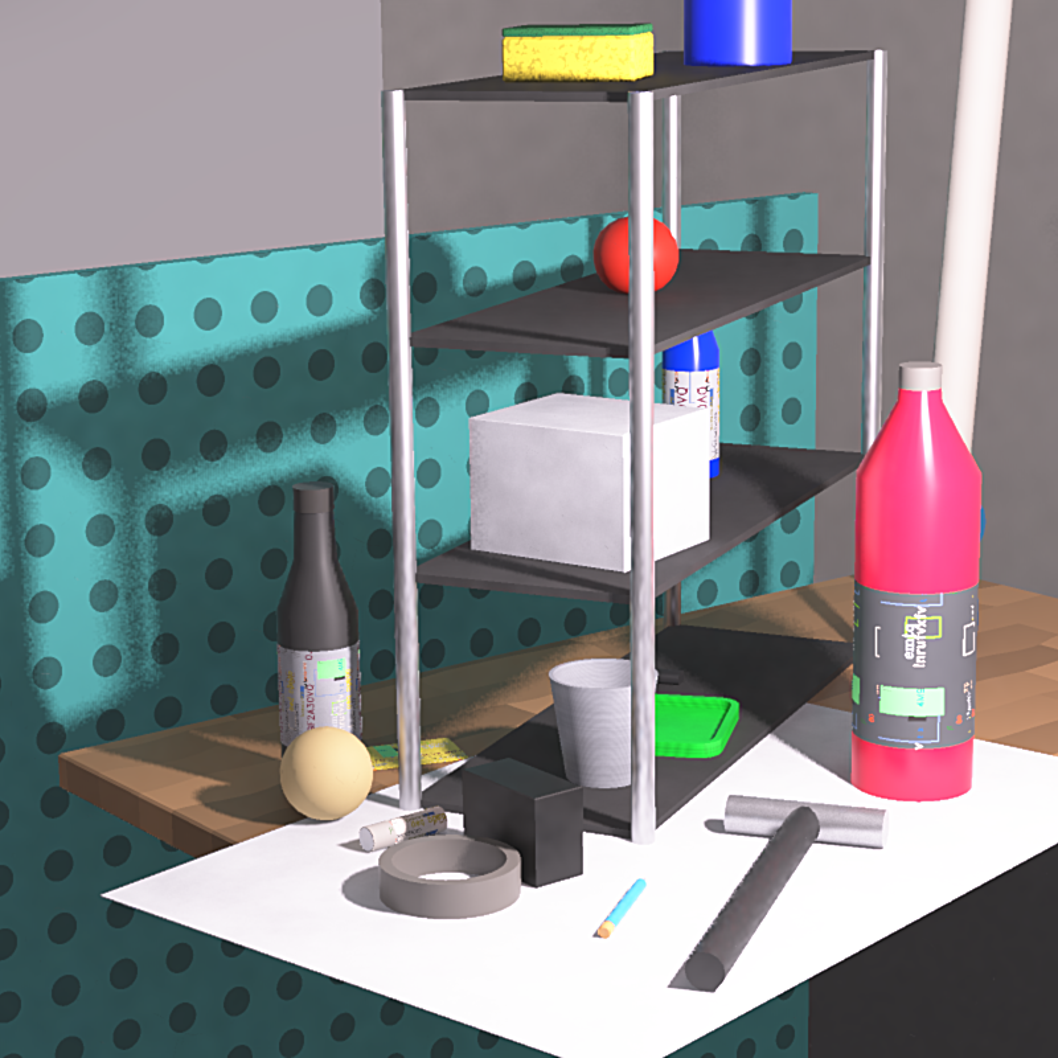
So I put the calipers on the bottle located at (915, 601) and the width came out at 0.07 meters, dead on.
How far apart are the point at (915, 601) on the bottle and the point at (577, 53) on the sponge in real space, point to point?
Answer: 0.37 meters
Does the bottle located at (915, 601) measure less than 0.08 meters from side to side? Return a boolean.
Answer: true
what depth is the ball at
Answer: 1.47 meters
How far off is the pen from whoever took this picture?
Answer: 1.34 meters
